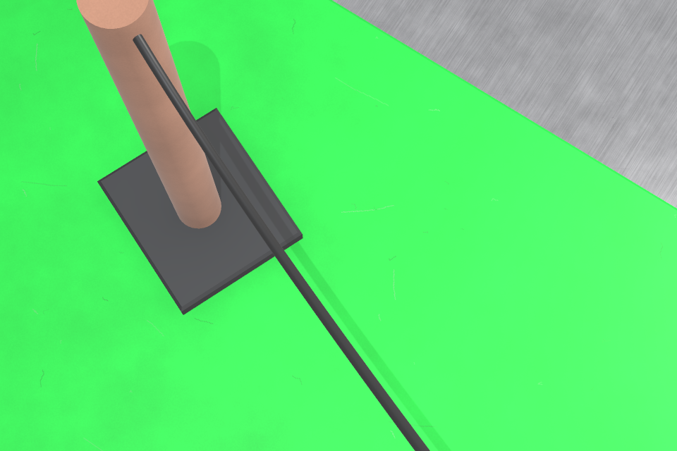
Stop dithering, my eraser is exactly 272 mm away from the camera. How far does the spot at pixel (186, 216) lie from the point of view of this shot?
Roughly 746 mm.

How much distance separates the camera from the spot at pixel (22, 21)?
Roughly 822 mm.

